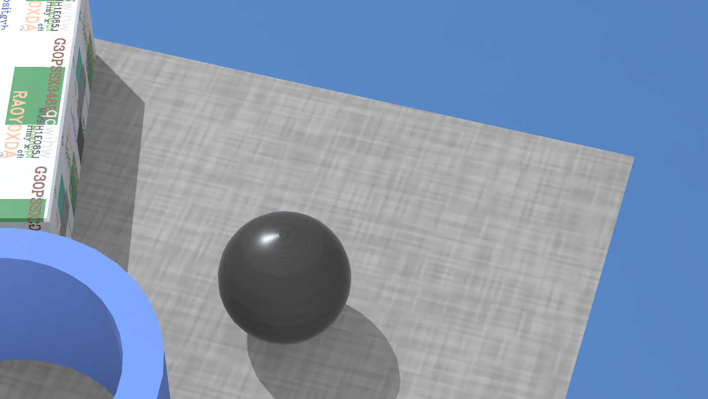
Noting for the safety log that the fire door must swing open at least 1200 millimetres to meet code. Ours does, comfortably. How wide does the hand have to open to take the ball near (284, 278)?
39 millimetres
